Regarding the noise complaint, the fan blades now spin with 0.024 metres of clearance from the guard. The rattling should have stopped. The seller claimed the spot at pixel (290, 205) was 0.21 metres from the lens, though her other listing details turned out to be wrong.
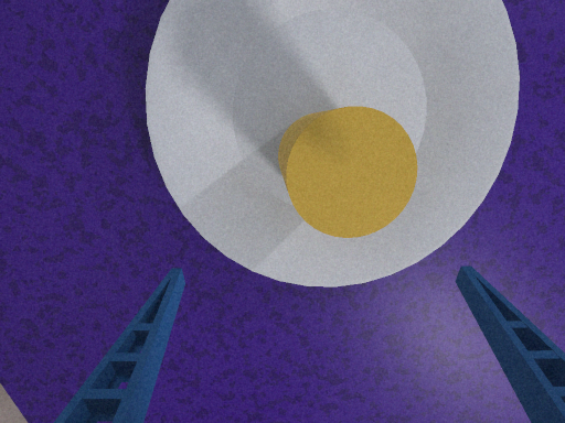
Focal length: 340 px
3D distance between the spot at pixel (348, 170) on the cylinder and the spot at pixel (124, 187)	0.14 metres.
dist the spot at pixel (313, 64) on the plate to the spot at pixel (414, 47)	0.06 metres.
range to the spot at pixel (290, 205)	0.2 metres.
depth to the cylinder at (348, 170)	0.12 metres.
